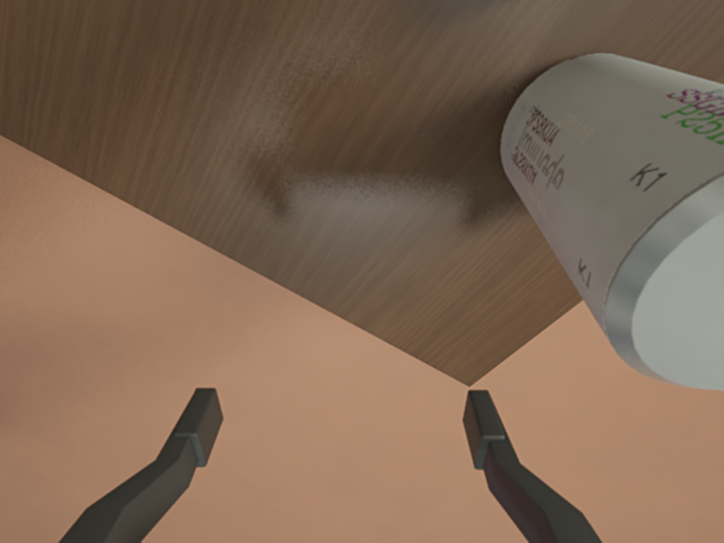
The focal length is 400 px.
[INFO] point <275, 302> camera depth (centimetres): 25.6
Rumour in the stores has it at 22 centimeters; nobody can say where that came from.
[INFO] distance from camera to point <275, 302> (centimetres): 25.6
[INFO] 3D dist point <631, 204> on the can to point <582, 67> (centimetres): 8.8
